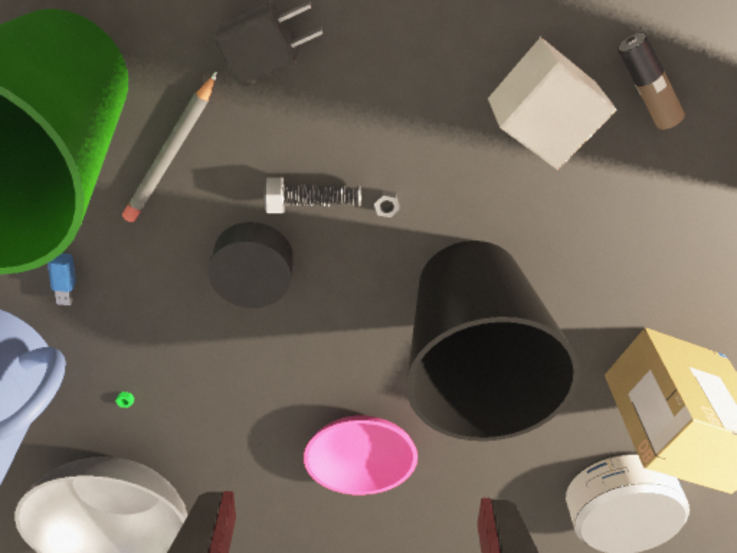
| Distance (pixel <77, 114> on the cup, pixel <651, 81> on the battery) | 0.263 meters |
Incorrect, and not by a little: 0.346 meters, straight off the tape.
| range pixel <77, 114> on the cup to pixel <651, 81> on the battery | 0.346 meters |
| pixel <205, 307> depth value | 0.572 meters |
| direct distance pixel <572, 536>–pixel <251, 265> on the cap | 0.505 meters |
